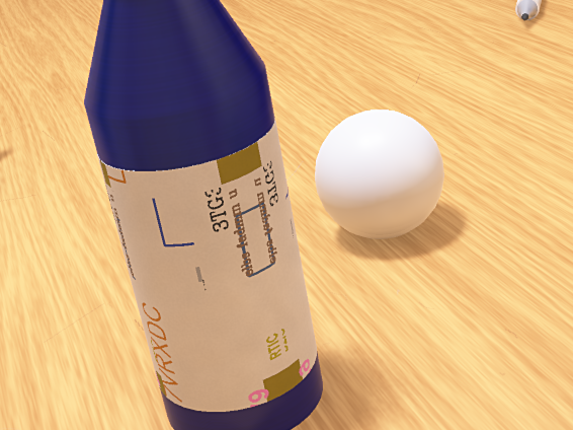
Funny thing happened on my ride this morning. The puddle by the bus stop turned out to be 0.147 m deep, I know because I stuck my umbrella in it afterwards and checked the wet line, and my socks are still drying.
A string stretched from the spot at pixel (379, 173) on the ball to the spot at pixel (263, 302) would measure 0.118 m.
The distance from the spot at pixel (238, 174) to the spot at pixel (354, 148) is 0.131 m.
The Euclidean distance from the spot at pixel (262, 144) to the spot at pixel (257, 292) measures 0.047 m.
